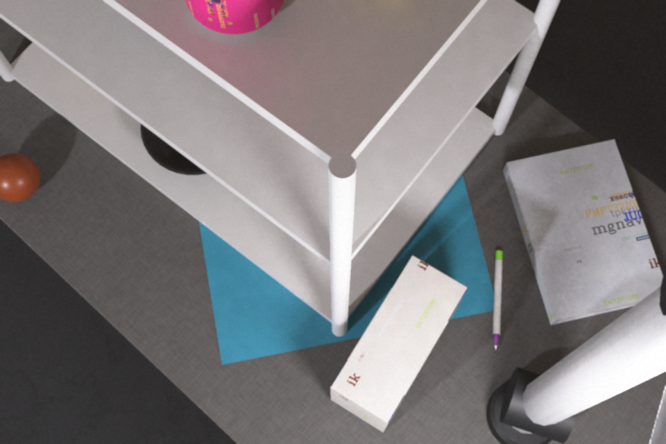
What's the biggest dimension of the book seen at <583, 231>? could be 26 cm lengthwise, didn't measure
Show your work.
Depth ≈ 103.2 cm
Opposite edges: (560, 151), (610, 310)
Span in pixels = √((610 − 560)² + (310 − 151)²) = 167 px
Focal length ≈ 900 px
True span = depth × span in pixels ÷ focal length = 103.2 × 167 ÷ 900 = 19.1 cm
